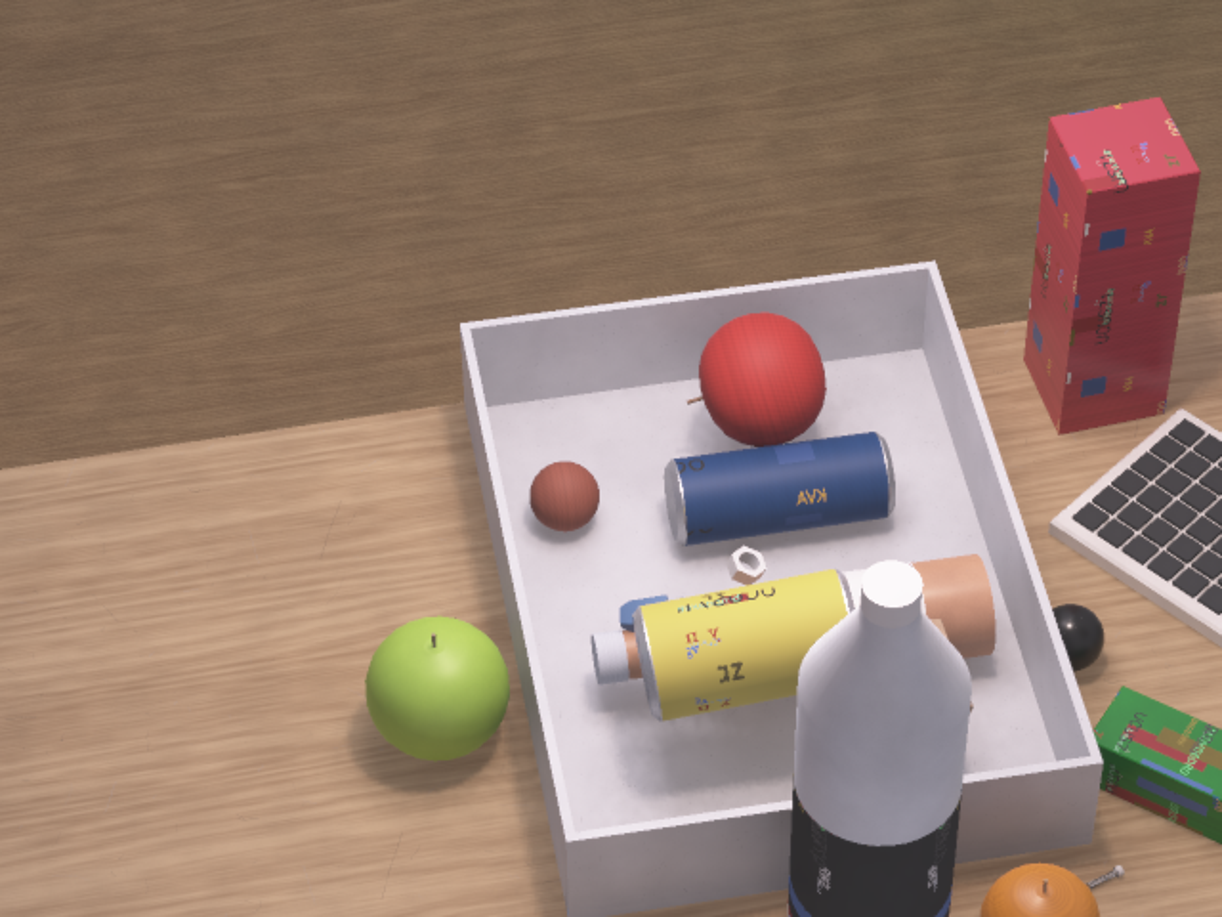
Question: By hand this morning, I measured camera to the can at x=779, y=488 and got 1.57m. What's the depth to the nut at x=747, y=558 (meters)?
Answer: 1.54m.

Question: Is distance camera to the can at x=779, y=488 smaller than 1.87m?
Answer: yes

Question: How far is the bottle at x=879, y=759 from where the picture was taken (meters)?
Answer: The depth is 1.31m.

